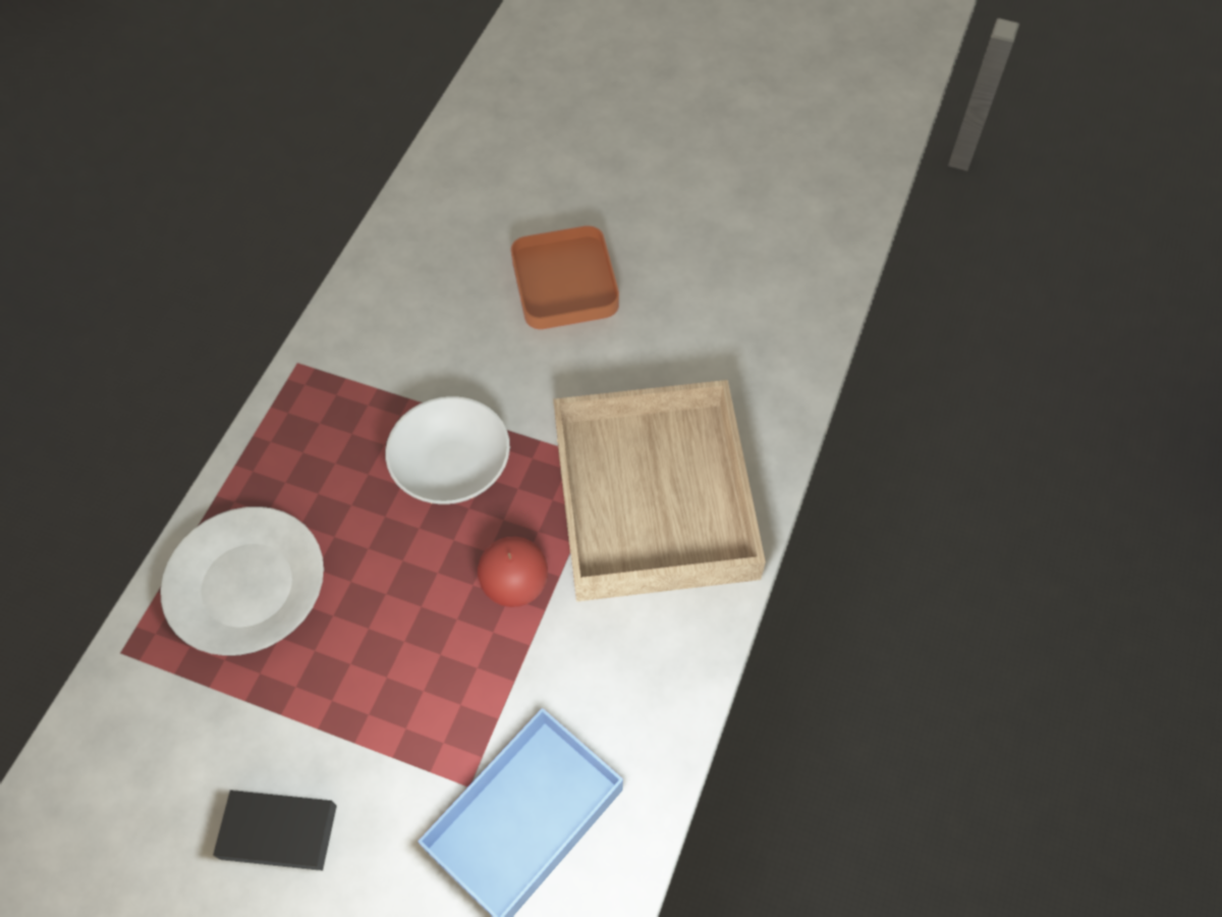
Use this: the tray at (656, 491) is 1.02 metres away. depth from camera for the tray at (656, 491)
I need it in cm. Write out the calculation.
Depth ≈ 102.0 cm, as given
Answer: 102.0 cm
